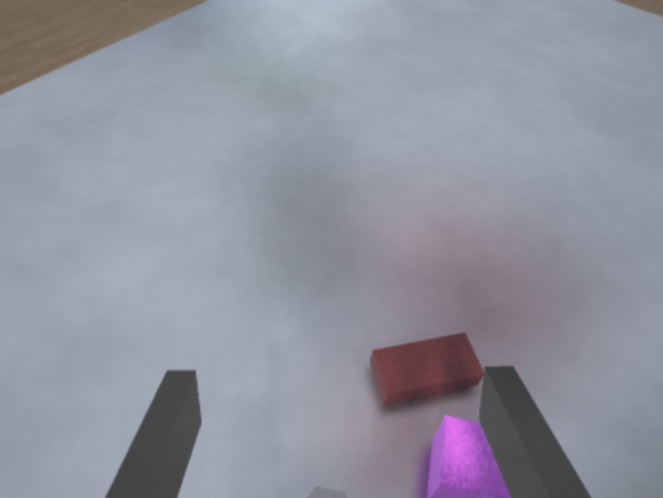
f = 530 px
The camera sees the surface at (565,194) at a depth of 0.438 meters.
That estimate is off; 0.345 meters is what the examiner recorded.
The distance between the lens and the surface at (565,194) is 0.345 meters.
